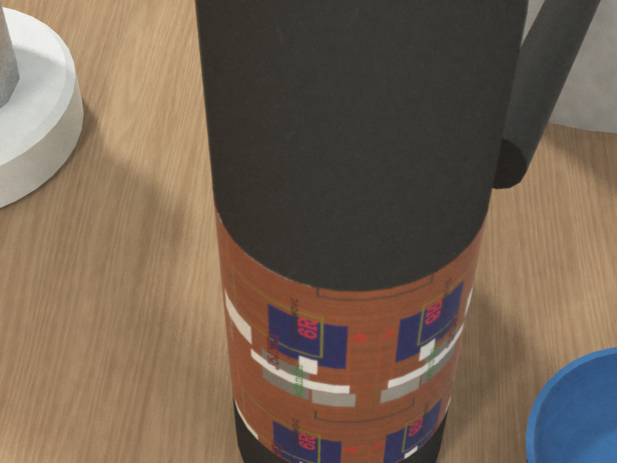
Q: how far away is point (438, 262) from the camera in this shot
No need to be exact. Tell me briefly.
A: Somewhere near 32 cm.
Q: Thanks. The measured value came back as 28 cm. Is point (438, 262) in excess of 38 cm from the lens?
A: nope
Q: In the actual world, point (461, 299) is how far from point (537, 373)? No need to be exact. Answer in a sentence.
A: I get 13 cm.
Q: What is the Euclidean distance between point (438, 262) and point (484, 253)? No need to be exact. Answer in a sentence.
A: I get 18 cm.
